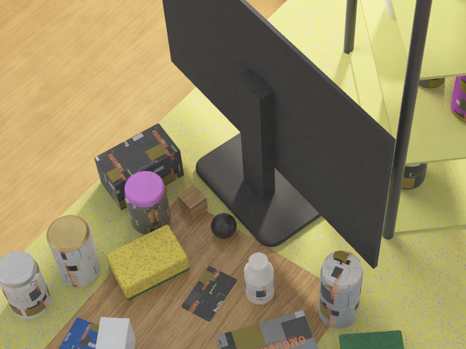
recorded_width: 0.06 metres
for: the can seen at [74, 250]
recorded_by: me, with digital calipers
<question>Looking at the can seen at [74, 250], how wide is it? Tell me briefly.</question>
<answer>0.06 metres</answer>
